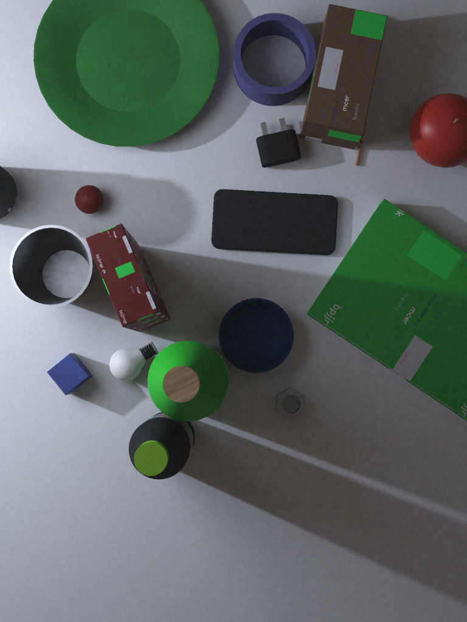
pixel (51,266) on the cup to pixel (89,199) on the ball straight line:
9 cm
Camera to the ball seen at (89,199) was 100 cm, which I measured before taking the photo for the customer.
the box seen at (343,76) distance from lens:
96 cm
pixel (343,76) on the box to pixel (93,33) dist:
29 cm
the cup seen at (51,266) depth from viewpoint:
102 cm
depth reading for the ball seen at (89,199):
100 cm
